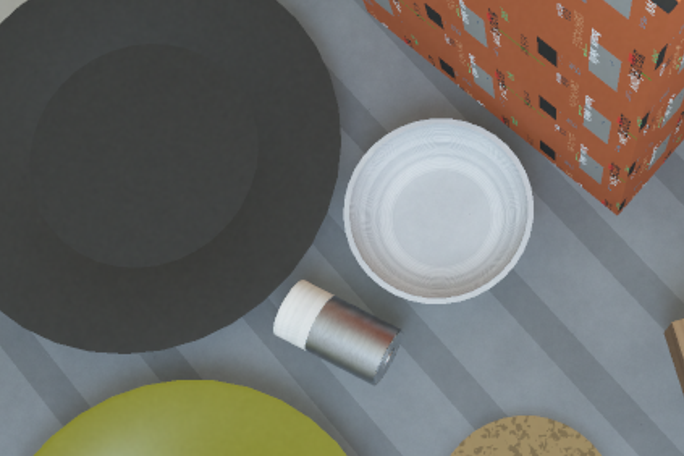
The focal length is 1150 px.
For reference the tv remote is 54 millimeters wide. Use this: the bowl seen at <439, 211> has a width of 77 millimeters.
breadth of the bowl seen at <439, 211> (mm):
77
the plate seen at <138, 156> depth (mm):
494
